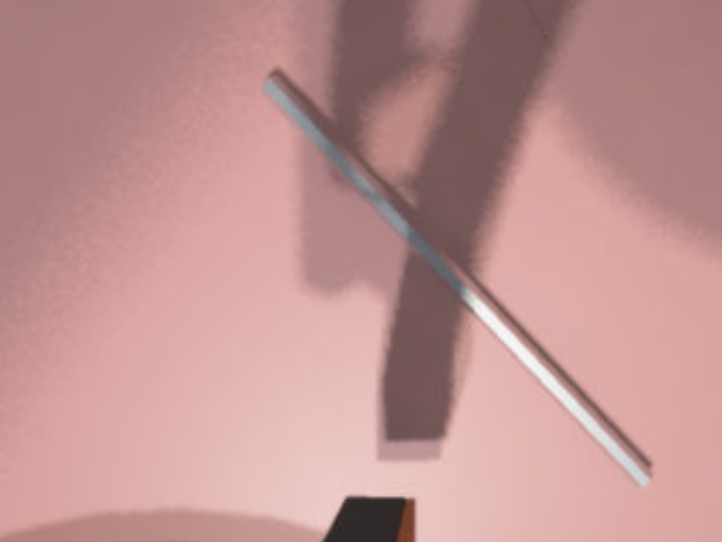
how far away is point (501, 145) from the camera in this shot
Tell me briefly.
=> 109 mm or so.
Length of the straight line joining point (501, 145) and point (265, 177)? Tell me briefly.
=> Straight line: 34 mm.
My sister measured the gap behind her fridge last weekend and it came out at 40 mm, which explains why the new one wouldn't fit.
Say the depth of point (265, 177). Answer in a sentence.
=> It's about 115 mm away.
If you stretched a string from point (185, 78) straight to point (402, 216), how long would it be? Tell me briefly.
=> About 36 mm, straight-line.
